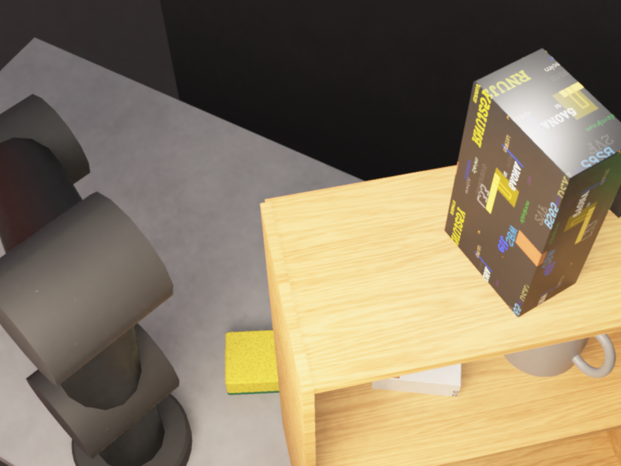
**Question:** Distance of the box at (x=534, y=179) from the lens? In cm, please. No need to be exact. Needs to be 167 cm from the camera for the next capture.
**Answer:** Close to 57 cm.

